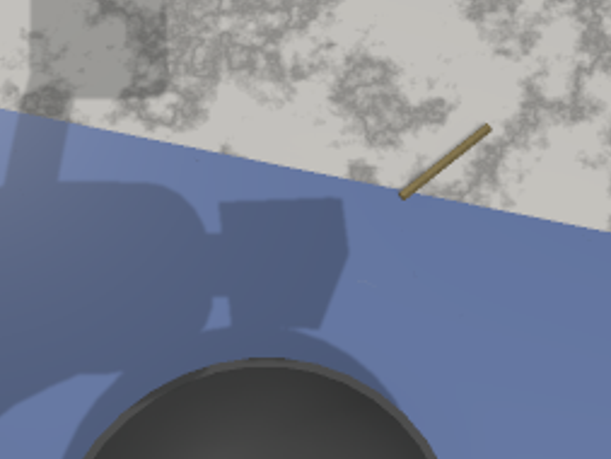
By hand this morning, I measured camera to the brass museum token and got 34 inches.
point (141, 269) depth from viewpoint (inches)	14
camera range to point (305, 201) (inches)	15
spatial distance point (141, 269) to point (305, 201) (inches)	3
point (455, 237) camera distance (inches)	14
